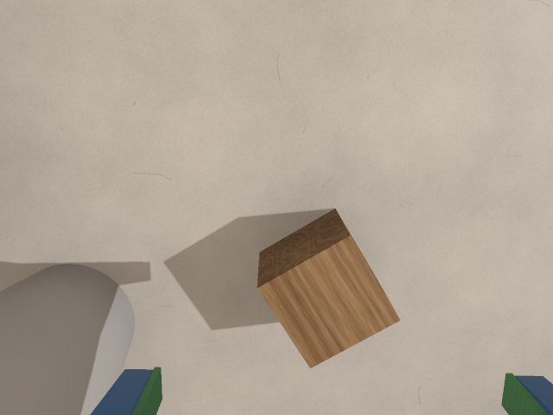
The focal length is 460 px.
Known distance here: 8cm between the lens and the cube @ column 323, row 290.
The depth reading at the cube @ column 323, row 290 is 8cm.
